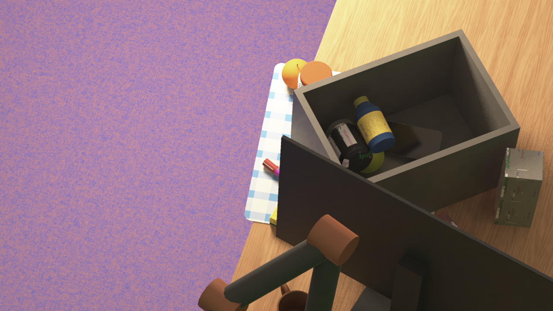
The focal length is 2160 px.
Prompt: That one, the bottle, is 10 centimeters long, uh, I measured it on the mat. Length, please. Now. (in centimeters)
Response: 10 centimeters

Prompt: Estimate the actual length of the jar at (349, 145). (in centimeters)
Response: 10 centimeters

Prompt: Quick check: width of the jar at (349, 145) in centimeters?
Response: 5 centimeters

